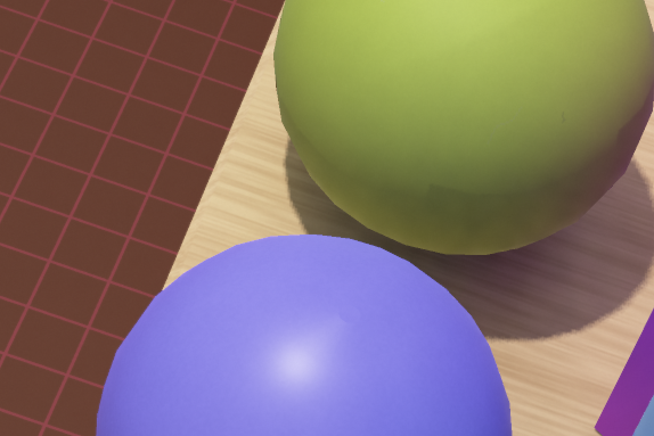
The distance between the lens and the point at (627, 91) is 42.4 cm.
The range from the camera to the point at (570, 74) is 41.4 cm.
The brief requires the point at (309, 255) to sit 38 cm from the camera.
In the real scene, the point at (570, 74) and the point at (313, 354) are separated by 9 cm, point to point.
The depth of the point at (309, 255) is 36.7 cm.
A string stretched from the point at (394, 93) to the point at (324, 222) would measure 5.1 cm.
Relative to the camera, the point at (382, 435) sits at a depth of 35 cm.
